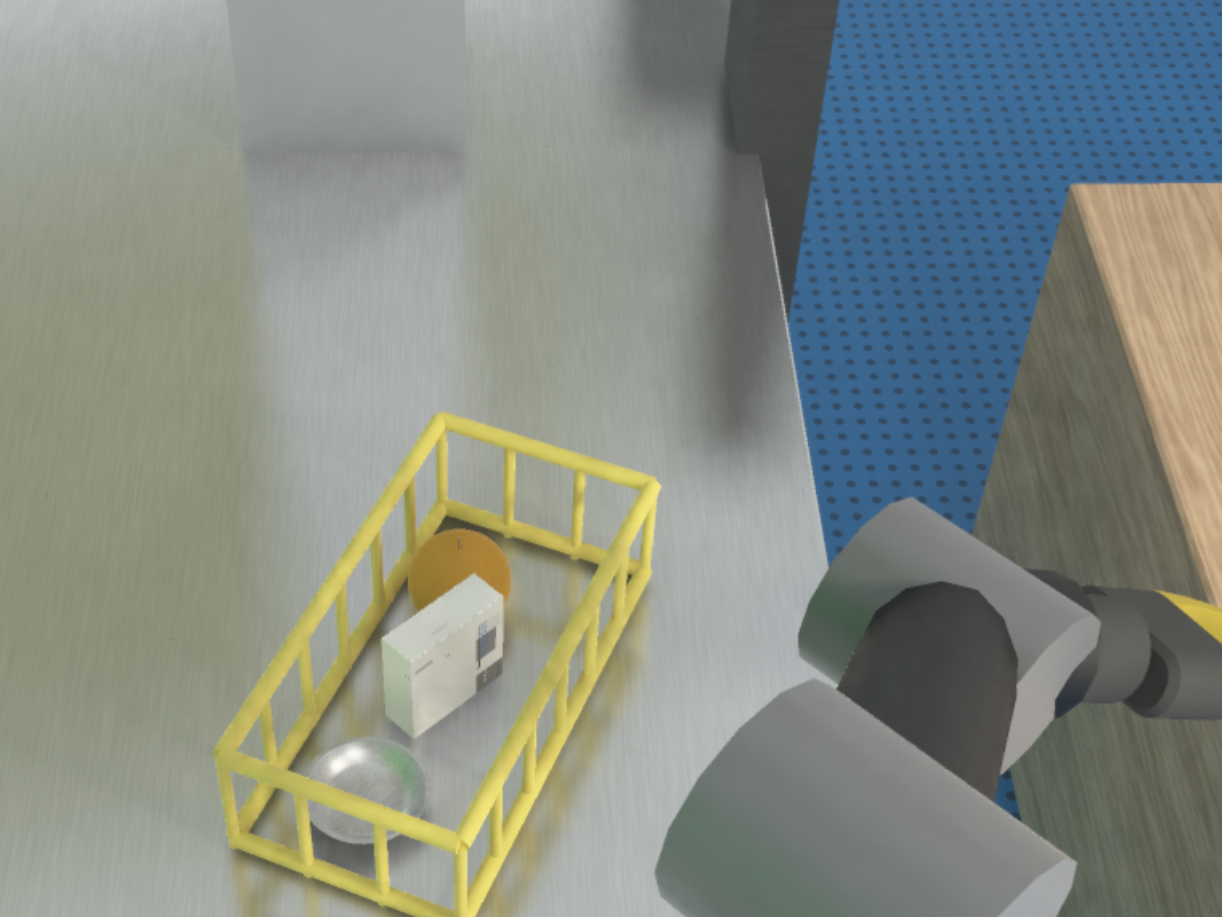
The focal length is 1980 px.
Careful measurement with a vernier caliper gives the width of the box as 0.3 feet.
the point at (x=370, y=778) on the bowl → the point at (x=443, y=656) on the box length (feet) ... 0.3
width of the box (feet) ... 0.3
